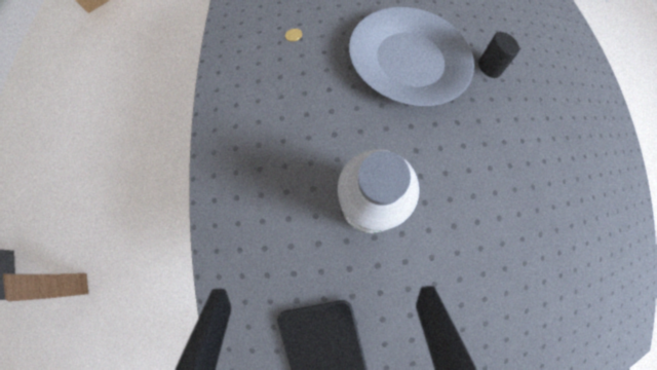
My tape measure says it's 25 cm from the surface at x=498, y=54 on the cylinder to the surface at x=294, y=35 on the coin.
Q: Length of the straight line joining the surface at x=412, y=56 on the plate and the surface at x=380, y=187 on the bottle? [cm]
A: Approximately 22.6 cm.
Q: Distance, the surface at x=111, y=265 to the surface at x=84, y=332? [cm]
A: Approximately 57.7 cm.
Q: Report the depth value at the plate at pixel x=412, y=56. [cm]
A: Approximately 30.2 cm.
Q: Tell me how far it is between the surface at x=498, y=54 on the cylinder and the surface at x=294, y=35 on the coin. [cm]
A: 25 cm.
